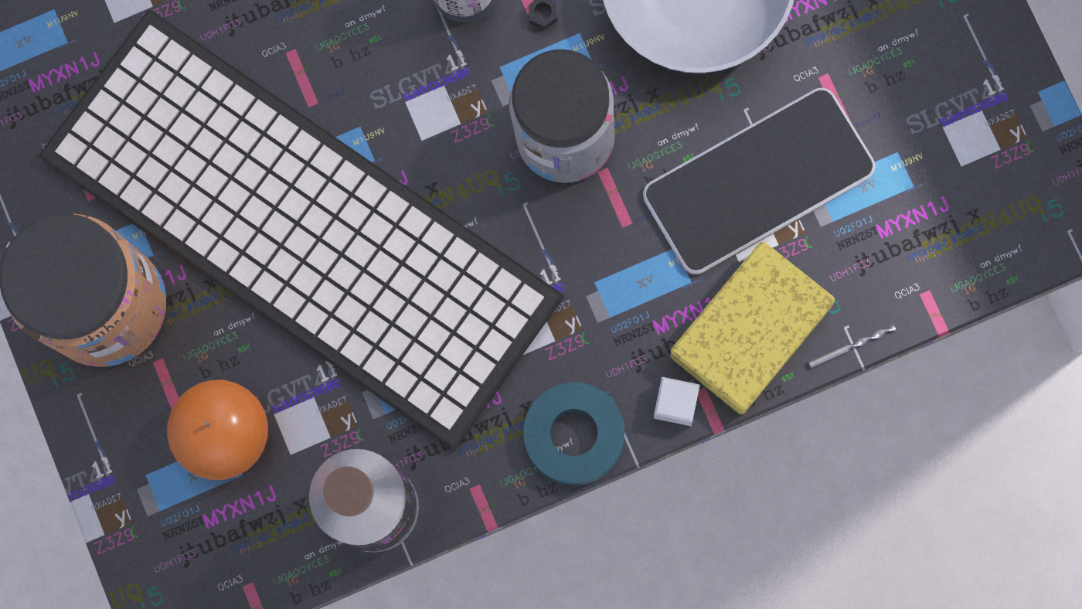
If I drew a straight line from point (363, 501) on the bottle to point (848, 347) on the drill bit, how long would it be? 36 cm
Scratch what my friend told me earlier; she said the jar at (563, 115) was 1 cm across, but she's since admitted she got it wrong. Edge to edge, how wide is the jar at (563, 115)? 7 cm
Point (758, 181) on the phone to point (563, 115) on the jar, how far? 17 cm
